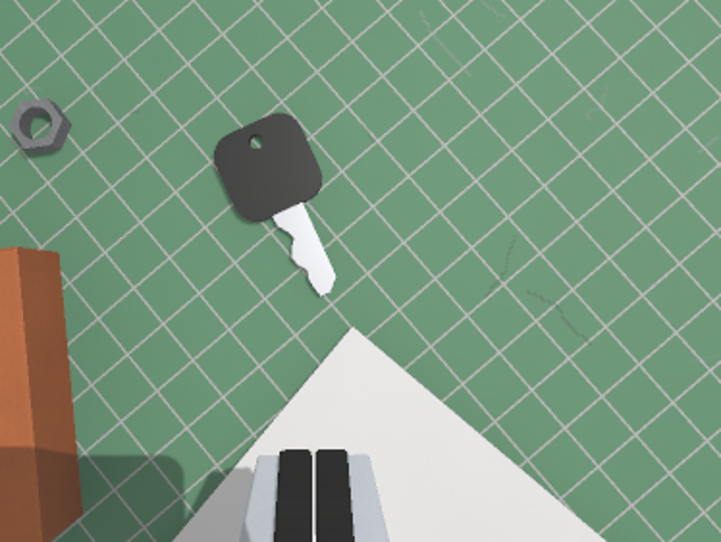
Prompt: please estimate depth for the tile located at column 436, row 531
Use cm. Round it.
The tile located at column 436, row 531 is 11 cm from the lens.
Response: 11

